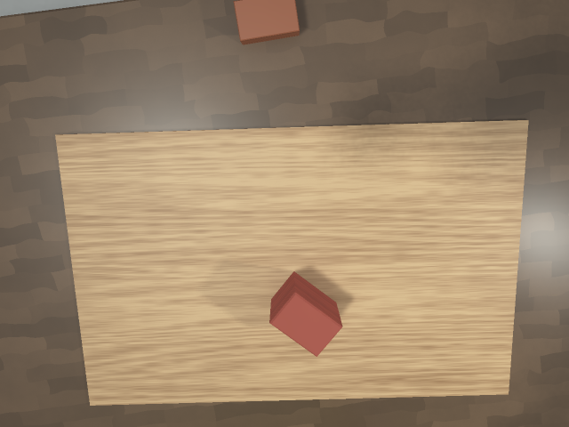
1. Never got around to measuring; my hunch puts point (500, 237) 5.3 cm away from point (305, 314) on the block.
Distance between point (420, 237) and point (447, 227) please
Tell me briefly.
Somewhere around 2.6 cm.
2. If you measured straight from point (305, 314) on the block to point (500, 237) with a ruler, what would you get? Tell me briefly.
It's about 19.3 cm.
